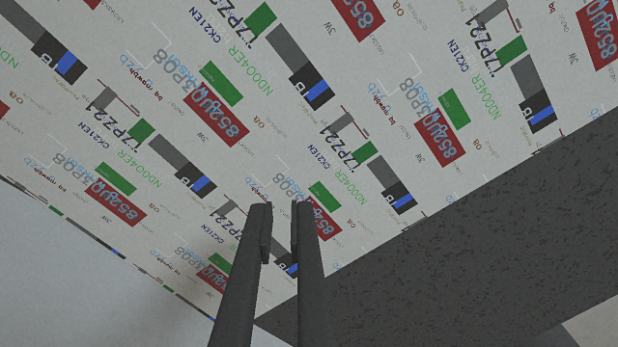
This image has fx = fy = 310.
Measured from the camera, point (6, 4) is 12 cm away.
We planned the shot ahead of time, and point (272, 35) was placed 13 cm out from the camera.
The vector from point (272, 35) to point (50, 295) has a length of 21 cm.
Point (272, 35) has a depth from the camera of 13 cm.
